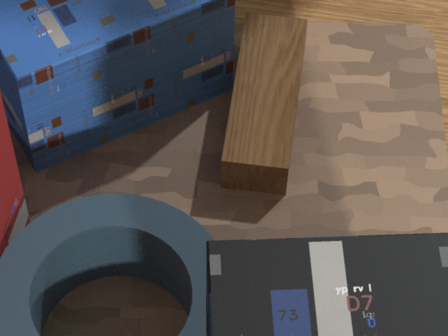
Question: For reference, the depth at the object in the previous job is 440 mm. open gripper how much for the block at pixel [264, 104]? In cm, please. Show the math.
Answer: Depth: about 64.1 cm
Opposite edges: (231, 99), (297, 107)
Span in pixels = sqrt((297 - 231)^2 + (107 - 99)^2) = 66 px
Focal length: about 1190 px
Physical span = depth * span in pixels / focal length = 64.1 * 66 / 1190 = 3.6 cm
